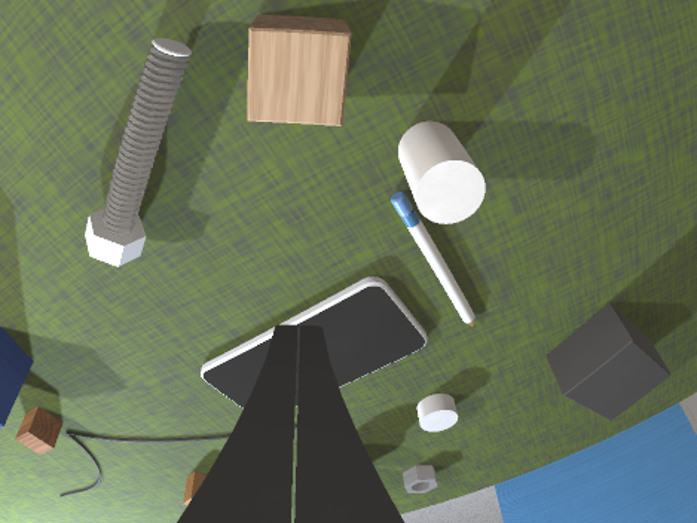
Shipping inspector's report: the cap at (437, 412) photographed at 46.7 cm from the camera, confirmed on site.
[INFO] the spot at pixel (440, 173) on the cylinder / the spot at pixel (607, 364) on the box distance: 27.3 cm
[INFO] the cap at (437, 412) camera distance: 46.7 cm
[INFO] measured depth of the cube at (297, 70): 23 cm
